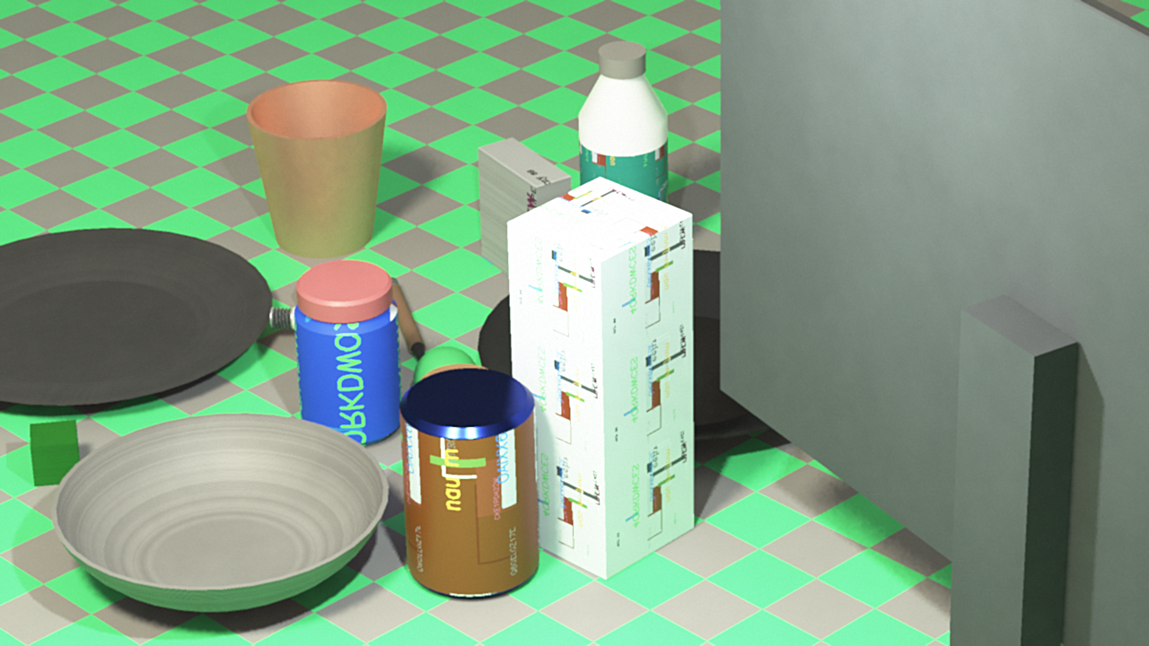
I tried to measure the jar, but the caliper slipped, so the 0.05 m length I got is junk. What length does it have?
0.11 m
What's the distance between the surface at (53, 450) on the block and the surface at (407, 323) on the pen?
0.26 m
